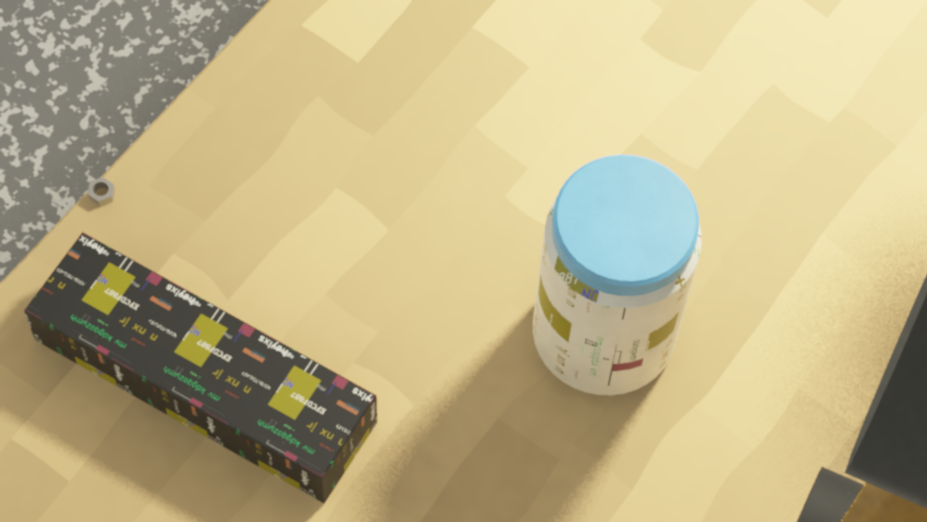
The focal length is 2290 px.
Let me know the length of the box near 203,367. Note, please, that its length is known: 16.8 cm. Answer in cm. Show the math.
True size = 16.8 cm (your figure)
There's nothing to calculate: the length is 16.8 cm.
